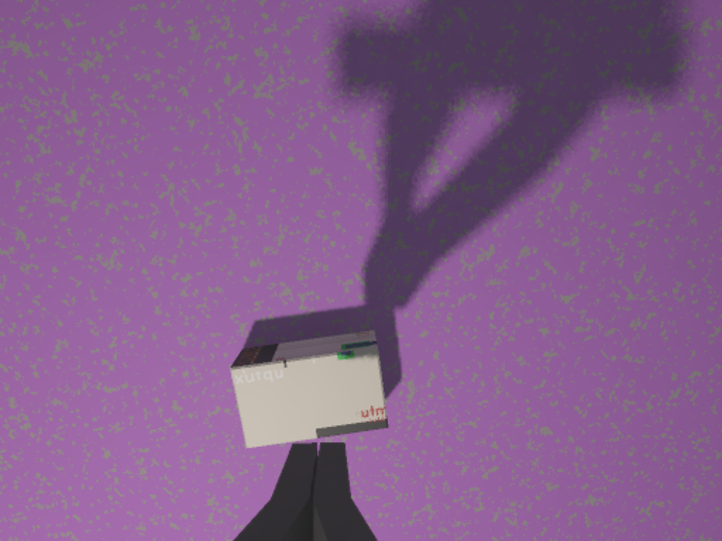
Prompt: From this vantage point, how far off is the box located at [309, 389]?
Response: 18.3 cm

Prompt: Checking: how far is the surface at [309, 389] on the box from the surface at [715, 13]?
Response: 23.9 cm

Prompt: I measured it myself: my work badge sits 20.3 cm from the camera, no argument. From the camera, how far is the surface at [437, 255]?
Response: 19.9 cm

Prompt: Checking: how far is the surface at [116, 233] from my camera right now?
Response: 19.2 cm

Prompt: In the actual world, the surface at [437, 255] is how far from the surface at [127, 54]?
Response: 15.9 cm

